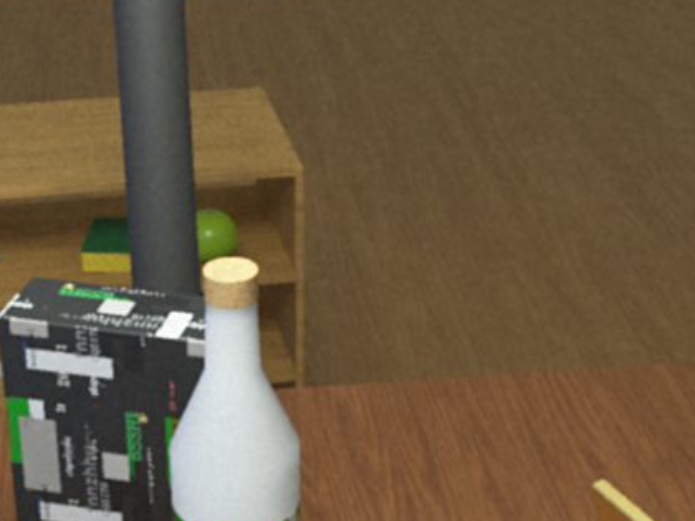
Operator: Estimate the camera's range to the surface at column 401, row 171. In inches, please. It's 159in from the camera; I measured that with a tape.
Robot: 159in
